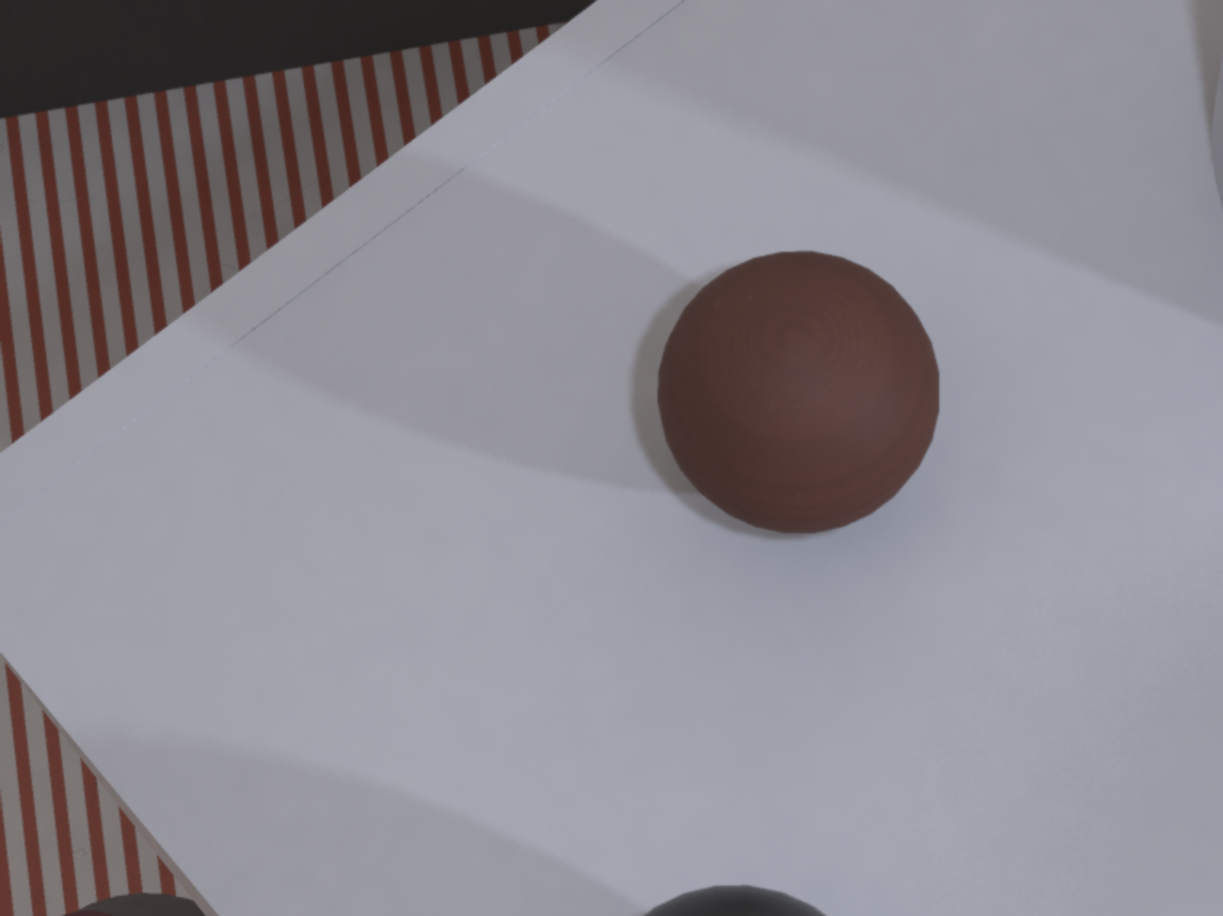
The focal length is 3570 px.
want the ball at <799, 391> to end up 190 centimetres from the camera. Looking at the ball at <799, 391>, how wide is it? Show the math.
Depth ≈ 49.4 cm
Endpoints: (658, 392), (938, 392)
Span in pixels = 938 - 658 = 280 px
True span = depth · span in pixels / focal length = 49.4 · 280 / 3570 = 3.9 cm
